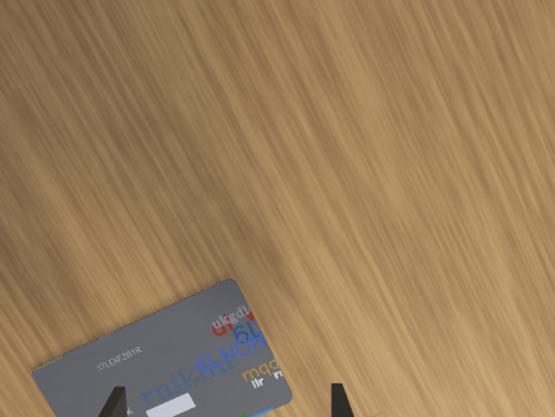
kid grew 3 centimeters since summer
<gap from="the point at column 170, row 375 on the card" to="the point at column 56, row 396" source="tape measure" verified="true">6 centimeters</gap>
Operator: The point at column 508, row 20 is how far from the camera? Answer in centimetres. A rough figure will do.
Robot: The depth is 24 centimeters.
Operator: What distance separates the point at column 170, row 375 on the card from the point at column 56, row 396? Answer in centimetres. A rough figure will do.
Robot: It comes to 6 centimeters.
